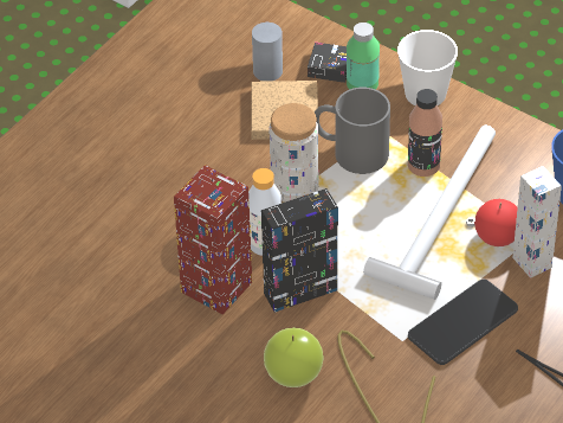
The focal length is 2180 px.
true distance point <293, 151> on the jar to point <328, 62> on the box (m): 0.3
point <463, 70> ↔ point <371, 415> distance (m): 1.8
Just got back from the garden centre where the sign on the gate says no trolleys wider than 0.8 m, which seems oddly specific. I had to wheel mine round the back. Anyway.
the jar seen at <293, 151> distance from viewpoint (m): 3.1
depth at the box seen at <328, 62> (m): 3.4
